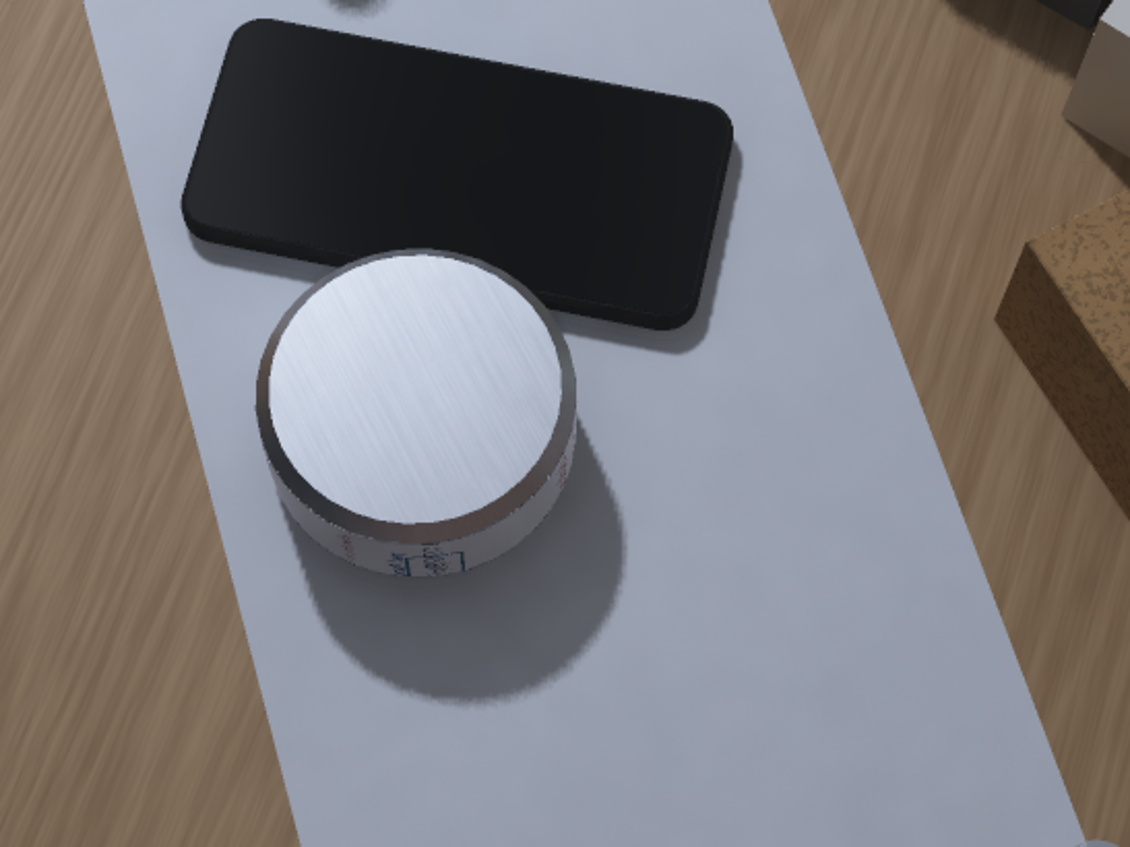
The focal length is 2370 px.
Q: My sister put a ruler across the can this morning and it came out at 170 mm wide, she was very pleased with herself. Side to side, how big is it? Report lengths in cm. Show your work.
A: True size ≈ 17.0 cm, as given
No estimate is needed, so the answer is 17.0 cm.
